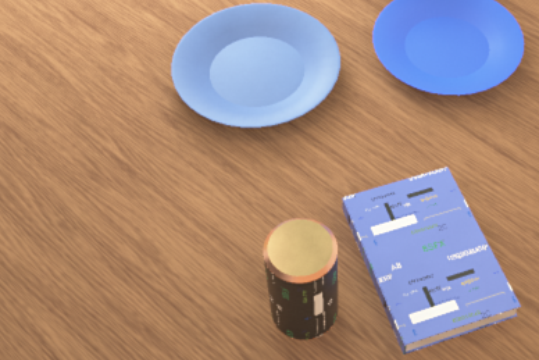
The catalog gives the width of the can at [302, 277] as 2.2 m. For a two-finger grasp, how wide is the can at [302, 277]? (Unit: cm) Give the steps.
2.2 m can't be right, so I'll go by the picture.
Depth ≈ 77.1 cm
Edges: (267, 279), (336, 279)
Size in the image = 336 − 267 = 69 px
Focal length ≈ 870 px
Actual size = depth × size in the image ÷ focal length = 77.1 × 69 ÷ 870 = 6.1 cm
